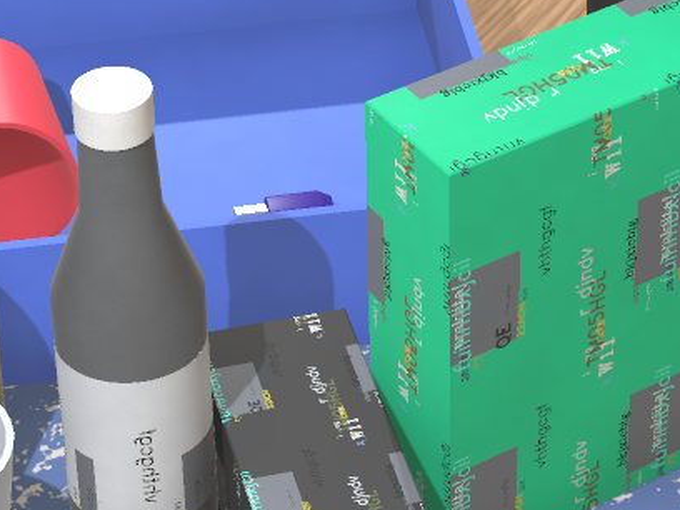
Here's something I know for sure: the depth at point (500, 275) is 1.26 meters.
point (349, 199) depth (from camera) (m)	1.54
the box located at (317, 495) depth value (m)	1.27
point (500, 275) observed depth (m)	1.26
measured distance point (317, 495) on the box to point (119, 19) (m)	0.43
